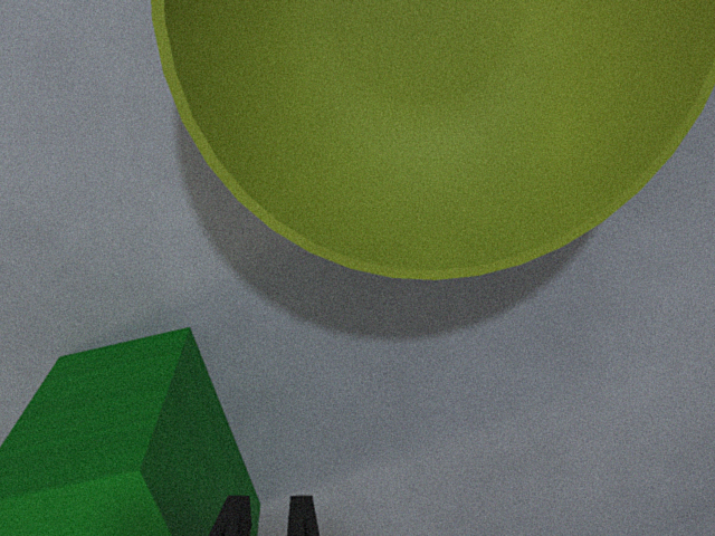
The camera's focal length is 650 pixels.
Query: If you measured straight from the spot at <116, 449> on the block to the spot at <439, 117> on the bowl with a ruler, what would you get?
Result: about 13.6 centimeters
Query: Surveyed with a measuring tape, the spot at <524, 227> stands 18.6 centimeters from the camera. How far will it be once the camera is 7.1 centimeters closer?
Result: 11.5 centimeters
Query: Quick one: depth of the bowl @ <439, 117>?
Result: about 20.2 centimeters
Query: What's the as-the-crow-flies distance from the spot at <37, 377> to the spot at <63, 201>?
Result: about 7.3 centimeters
